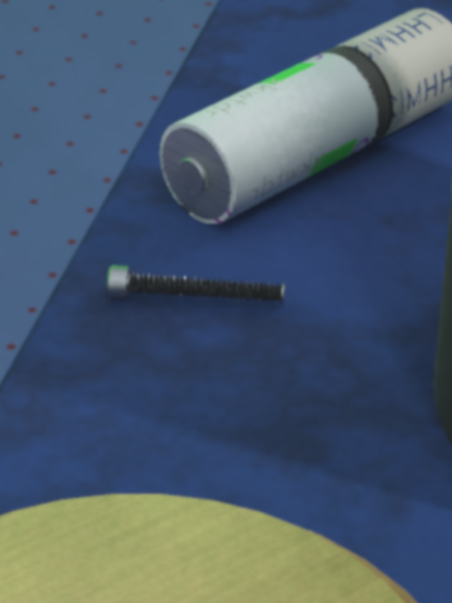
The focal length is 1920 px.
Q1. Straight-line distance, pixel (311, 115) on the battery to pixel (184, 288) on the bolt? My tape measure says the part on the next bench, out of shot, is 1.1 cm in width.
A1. 4.8 cm

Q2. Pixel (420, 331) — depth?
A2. 34.5 cm

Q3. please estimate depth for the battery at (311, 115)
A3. 37.2 cm

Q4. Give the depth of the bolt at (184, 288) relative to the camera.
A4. 34.8 cm

